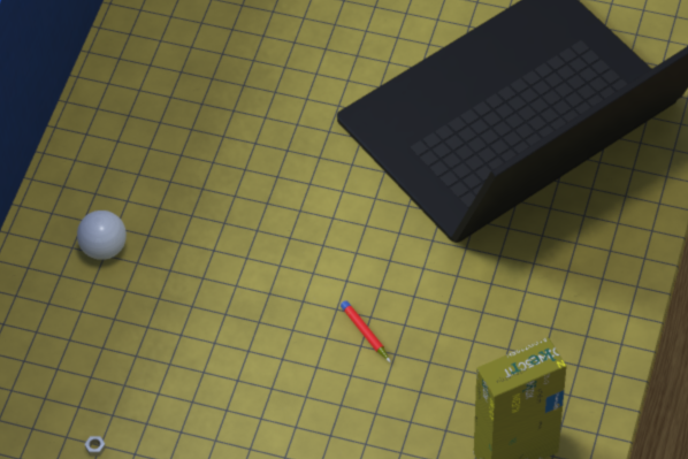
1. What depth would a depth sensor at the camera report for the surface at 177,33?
~3.03 meters
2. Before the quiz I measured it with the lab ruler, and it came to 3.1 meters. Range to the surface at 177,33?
3.1 meters
